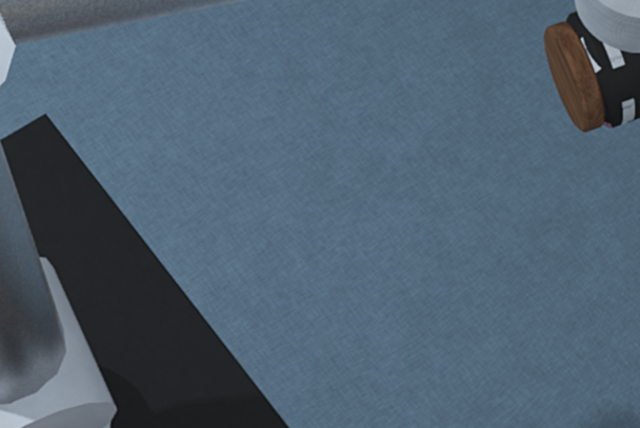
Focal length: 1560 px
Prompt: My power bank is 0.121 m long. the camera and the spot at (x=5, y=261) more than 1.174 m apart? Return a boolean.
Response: false

